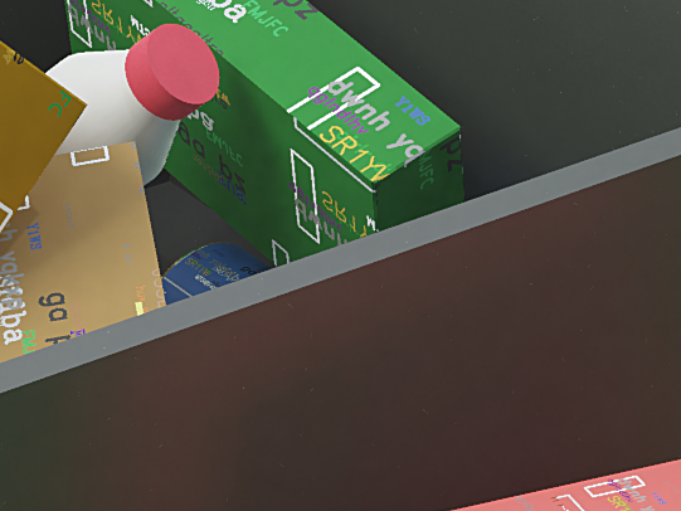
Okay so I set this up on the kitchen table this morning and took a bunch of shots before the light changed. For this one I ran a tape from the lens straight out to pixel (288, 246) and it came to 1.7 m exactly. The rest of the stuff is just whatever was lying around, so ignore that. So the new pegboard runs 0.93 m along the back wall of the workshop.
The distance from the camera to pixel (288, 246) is 1.7 m.
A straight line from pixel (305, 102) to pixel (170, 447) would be 0.3 m long.
